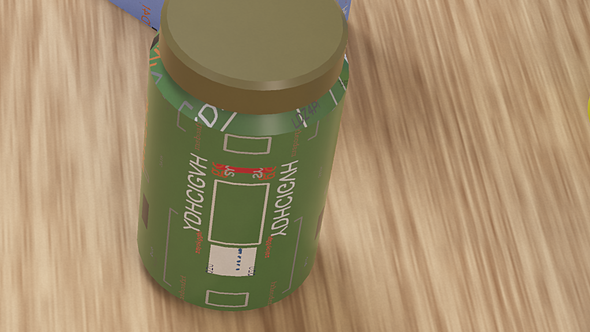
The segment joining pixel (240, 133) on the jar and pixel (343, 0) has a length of 0.186 metres.
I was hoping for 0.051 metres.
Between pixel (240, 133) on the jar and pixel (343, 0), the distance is 0.186 metres.
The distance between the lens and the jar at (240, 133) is 0.564 metres.
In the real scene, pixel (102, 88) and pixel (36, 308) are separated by 0.115 metres, point to point.
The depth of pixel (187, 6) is 0.573 metres.
